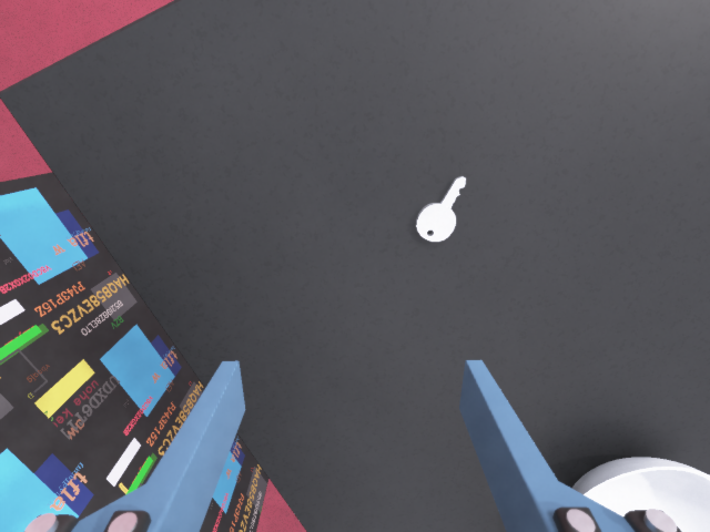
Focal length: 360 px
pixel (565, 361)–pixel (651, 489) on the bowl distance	16 centimeters
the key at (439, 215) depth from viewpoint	21 centimeters
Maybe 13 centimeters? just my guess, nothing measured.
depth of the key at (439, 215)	21 centimeters
